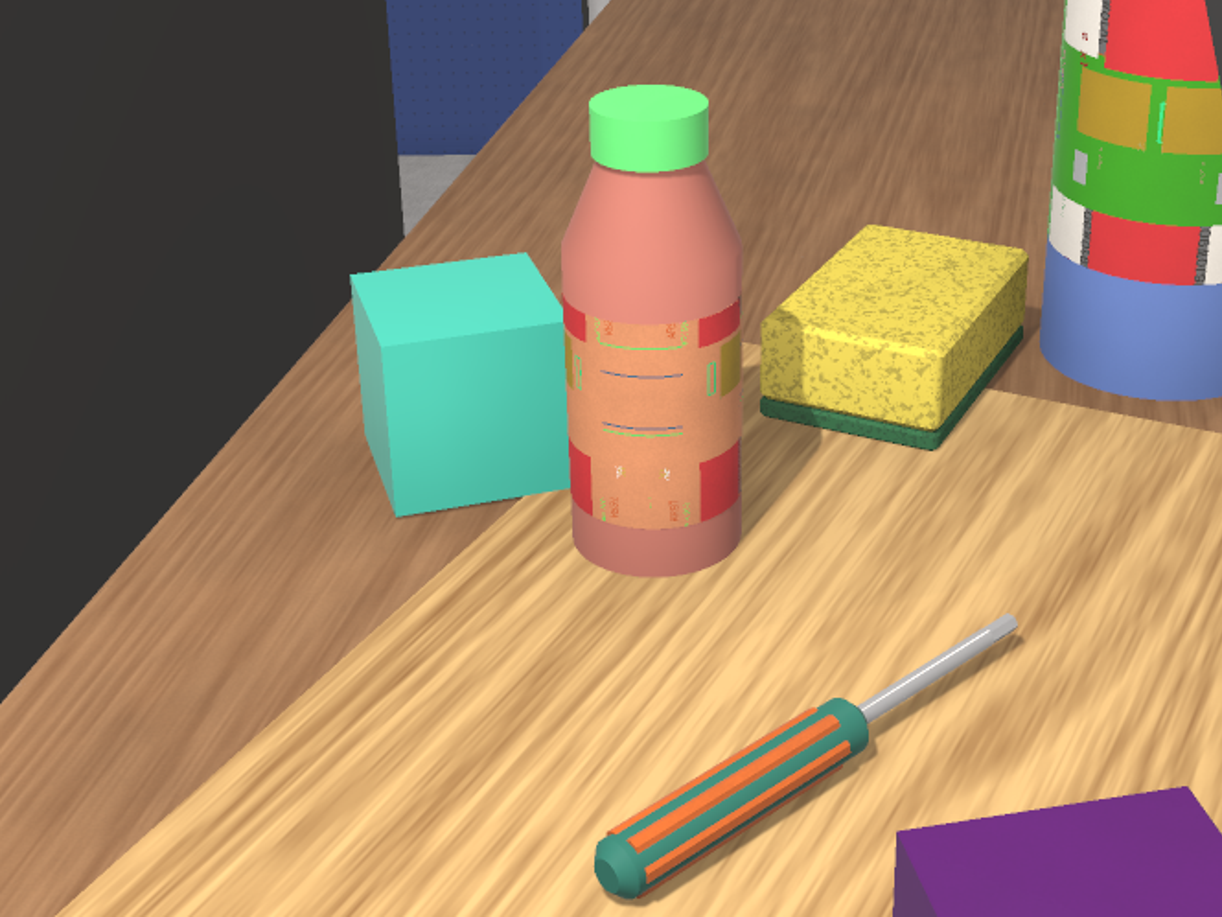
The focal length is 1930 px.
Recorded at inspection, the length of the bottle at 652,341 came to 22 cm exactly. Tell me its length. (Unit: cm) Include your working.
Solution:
True size ≈ 22.0 cm (given)
No estimate is needed, so the answer is 22.0 cm.
